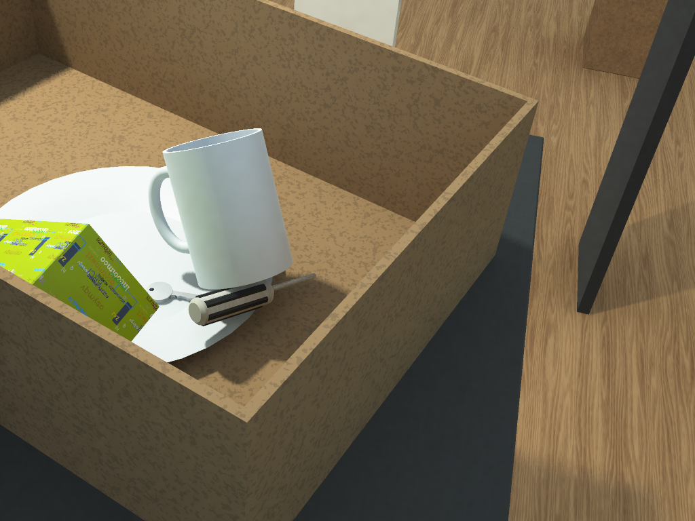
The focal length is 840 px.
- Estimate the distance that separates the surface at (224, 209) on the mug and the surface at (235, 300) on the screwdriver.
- around 0.073 meters
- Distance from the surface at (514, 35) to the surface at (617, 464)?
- around 1.933 meters
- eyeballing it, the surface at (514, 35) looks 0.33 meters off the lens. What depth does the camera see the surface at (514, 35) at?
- around 3.192 meters
